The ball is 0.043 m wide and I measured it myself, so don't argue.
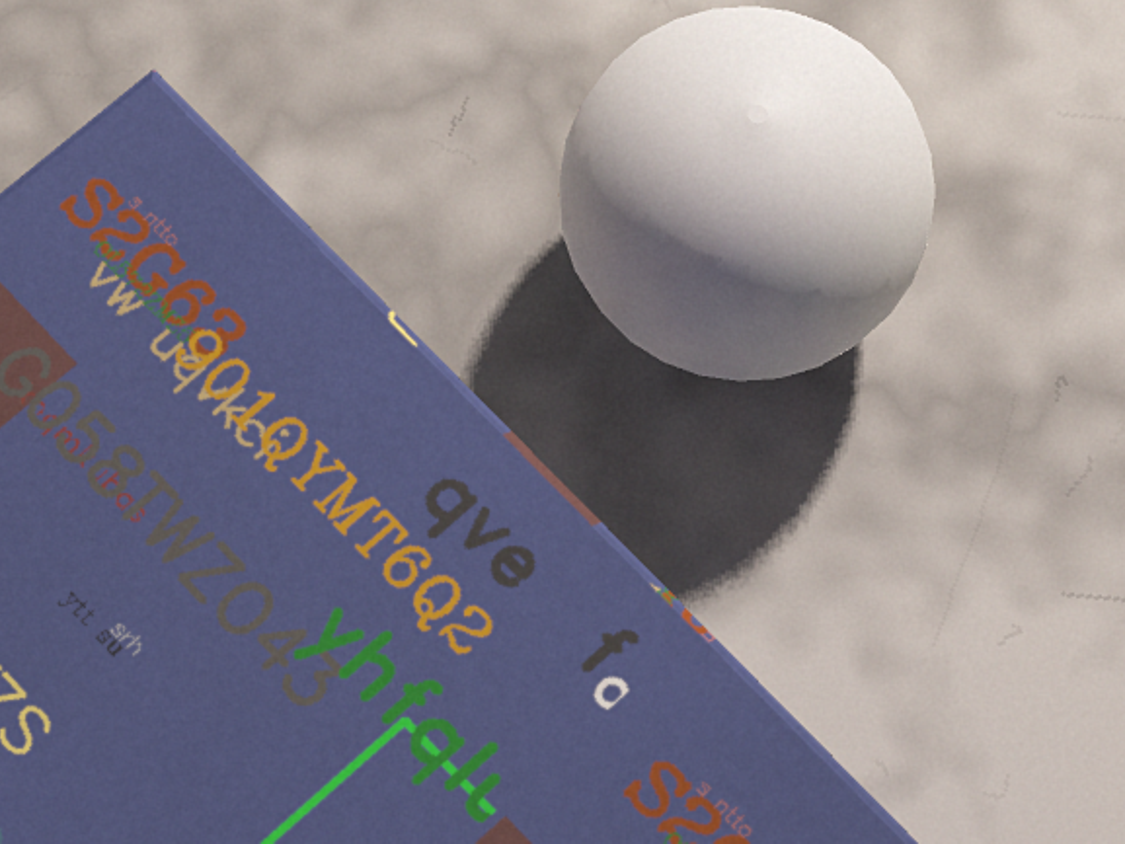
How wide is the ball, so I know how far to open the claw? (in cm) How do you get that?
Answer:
Real span = 4.3 cm (given)
So the width is 4.3 cm.
